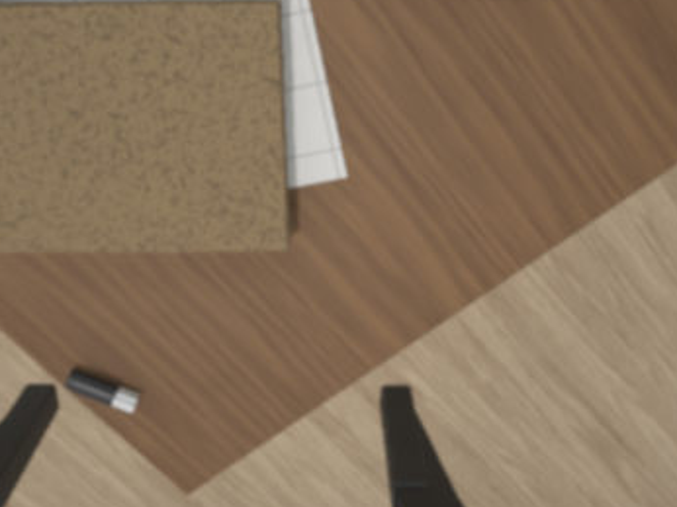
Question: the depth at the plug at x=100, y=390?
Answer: About 47.8 centimetres

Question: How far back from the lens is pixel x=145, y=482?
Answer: About 162.5 centimetres

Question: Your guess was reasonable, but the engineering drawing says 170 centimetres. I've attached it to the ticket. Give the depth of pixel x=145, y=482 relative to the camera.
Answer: 170 centimetres

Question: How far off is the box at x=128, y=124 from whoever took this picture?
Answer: About 40.5 centimetres

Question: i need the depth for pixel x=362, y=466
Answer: About 167.3 centimetres

